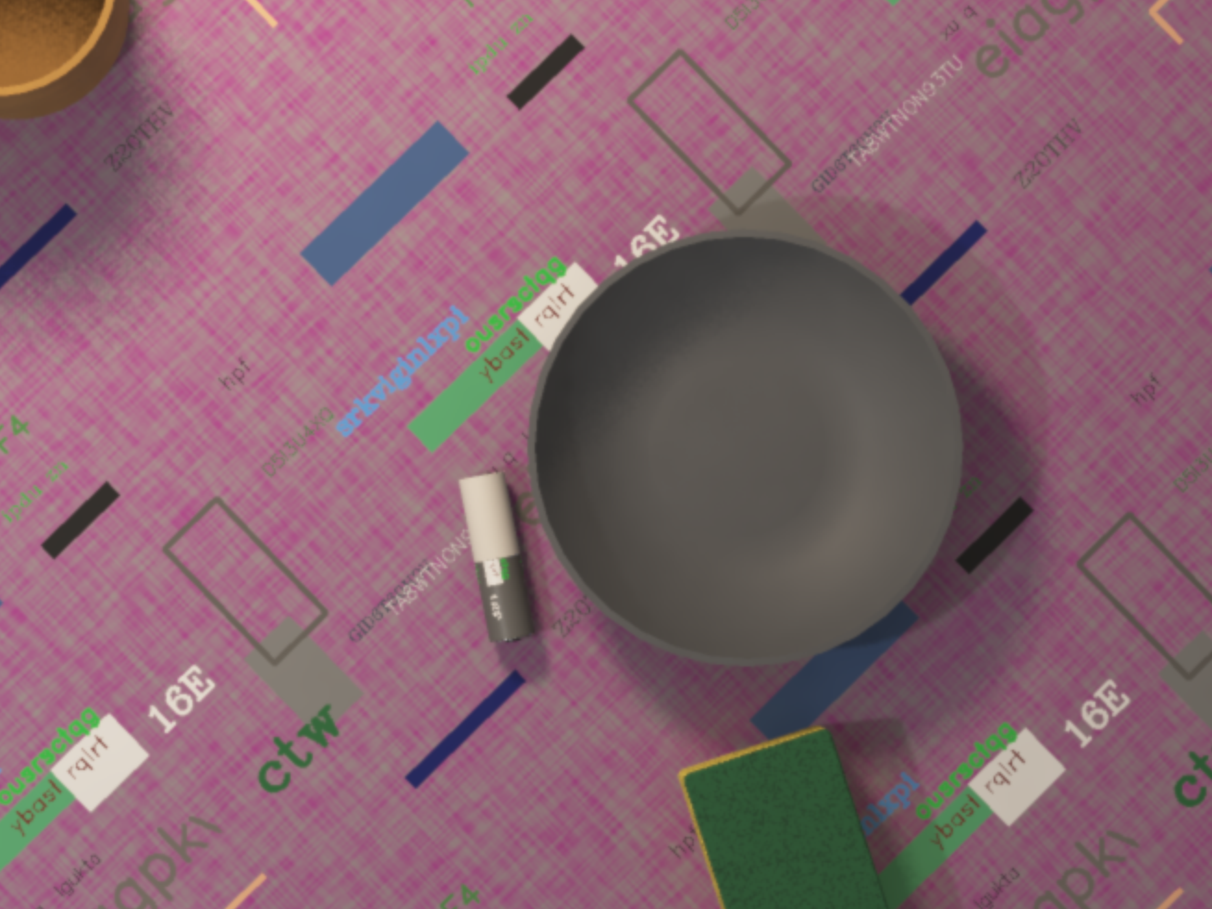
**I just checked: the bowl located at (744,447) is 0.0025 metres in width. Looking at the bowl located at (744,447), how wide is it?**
Roughly 0.17 metres. The 0.0025 metres figure must have the wrong number or unit.

